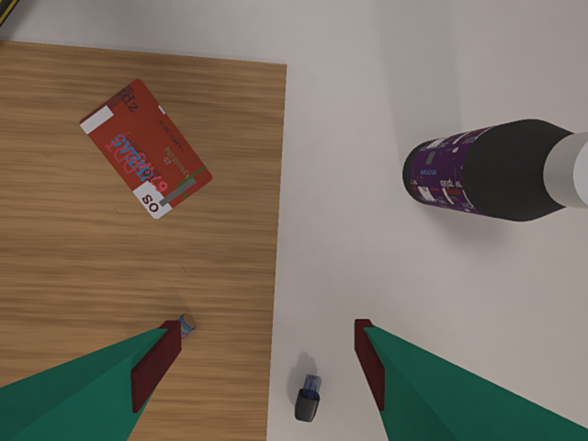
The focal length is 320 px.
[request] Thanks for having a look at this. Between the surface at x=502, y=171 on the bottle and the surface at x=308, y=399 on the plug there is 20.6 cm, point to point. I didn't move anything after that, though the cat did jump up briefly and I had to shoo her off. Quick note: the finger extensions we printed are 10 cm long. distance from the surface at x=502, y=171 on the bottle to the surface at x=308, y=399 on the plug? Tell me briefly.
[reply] 20.6 cm, as you mentioned.
